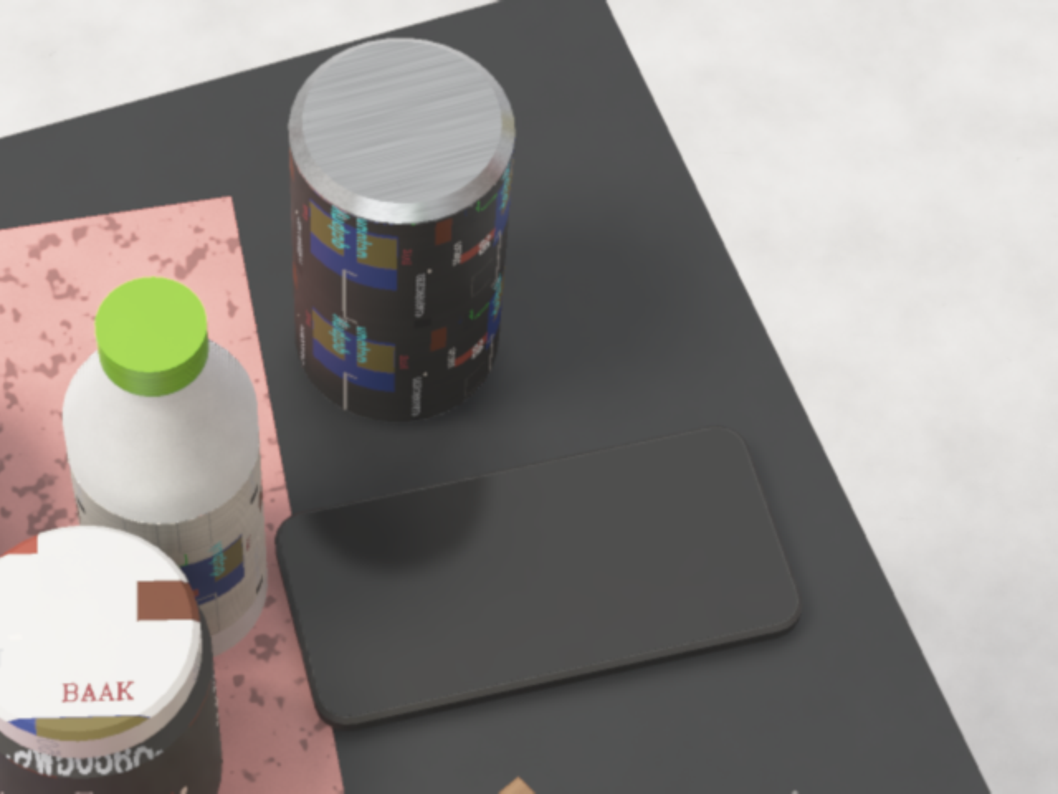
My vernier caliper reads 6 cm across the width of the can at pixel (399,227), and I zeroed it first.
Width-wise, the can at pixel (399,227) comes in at 6 cm.
